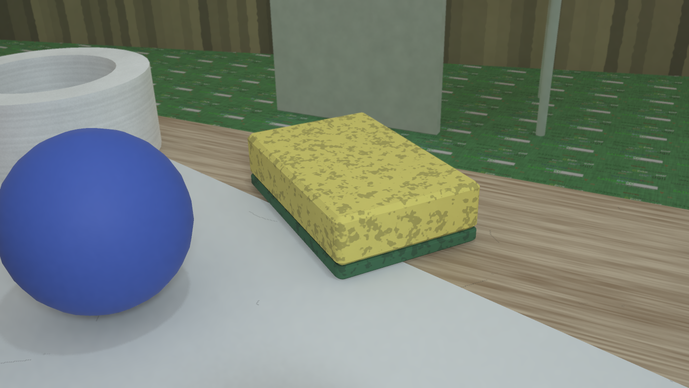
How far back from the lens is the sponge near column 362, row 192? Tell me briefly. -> It's 10.4 inches away.
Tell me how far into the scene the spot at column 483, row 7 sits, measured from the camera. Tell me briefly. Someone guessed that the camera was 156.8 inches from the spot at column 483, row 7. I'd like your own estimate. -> The camera is 105.4 inches from the spot at column 483, row 7.
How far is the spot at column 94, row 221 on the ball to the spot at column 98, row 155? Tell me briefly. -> Just about 0.9 inches.
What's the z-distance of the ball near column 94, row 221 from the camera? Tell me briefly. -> It's about 8 inches away.
